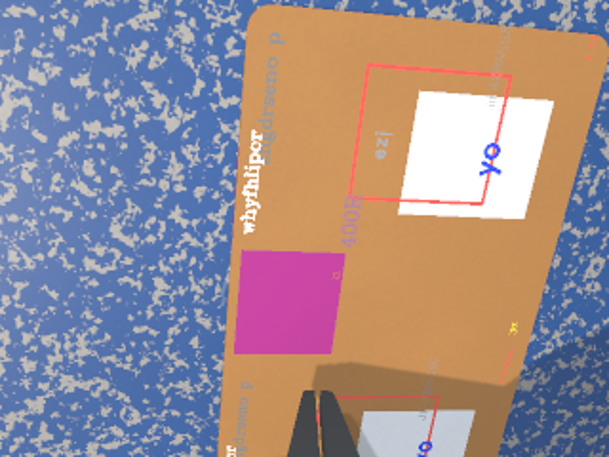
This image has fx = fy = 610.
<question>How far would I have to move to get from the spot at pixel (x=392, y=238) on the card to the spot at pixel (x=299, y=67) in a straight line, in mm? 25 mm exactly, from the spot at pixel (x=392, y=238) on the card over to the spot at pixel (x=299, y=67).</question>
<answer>25 mm</answer>
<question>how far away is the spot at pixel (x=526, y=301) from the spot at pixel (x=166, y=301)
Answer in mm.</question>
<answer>Approximately 51 mm</answer>
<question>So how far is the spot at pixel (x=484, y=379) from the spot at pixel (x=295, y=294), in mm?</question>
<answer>Approximately 33 mm</answer>
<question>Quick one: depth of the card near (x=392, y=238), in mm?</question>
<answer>Approximately 81 mm</answer>
